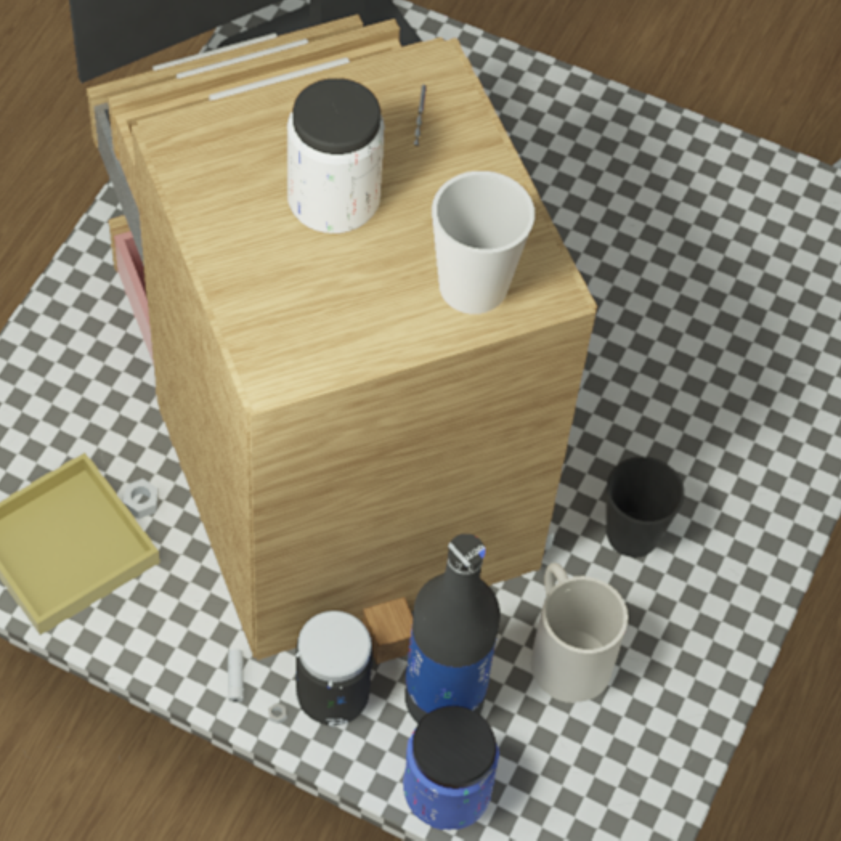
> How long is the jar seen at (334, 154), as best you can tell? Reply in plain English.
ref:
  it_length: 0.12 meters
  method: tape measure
The true length of the jar seen at (334, 154), not its pixel size, is 0.12 meters.
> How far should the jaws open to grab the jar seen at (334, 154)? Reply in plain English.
In reality, the jar seen at (334, 154) is 0.07 meters wide.
